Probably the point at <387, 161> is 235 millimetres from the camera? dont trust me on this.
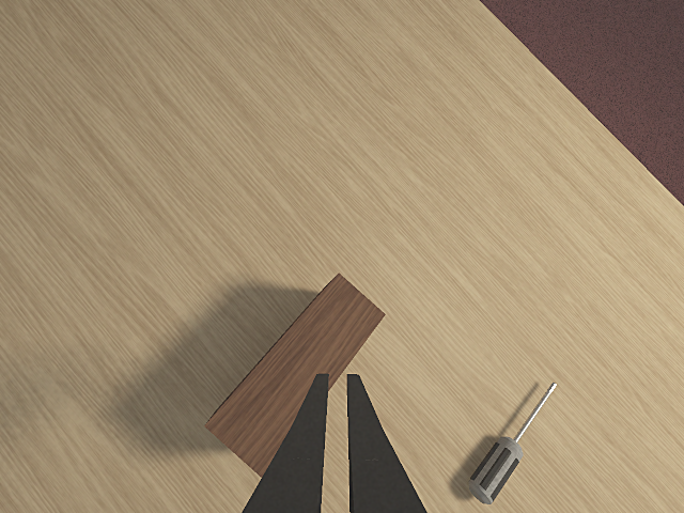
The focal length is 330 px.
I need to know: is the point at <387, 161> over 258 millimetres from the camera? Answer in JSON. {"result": true}
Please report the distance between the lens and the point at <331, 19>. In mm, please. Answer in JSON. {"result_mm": 348}
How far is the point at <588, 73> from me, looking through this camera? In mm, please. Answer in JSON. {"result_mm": 1698}
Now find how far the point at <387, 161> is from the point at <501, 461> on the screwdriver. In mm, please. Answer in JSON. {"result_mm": 258}
